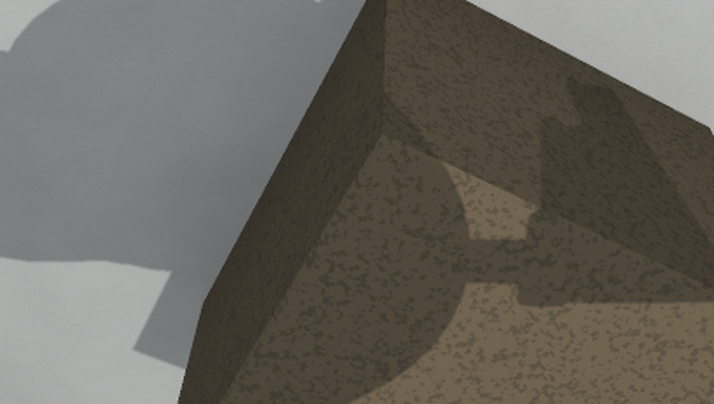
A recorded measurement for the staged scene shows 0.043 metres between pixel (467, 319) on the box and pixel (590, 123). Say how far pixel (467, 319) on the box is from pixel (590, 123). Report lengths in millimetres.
43 millimetres

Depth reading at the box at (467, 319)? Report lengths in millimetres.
around 140 millimetres

